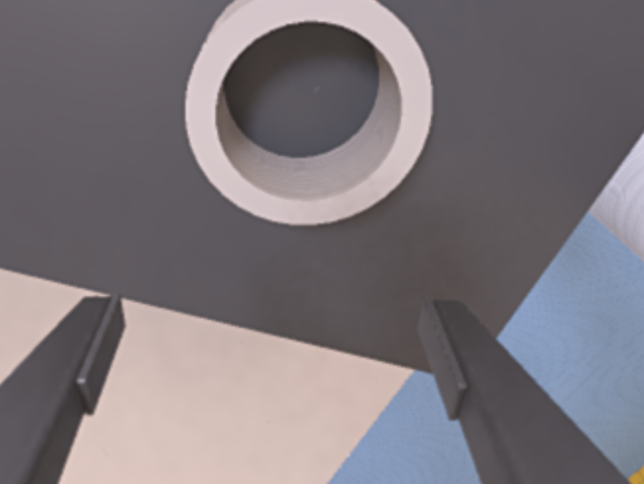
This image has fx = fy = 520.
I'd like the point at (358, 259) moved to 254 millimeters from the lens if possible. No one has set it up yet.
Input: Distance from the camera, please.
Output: 311 millimeters
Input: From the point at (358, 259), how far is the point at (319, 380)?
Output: 103 millimeters
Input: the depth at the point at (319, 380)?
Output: 366 millimeters
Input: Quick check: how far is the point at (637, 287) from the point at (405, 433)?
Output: 678 millimeters
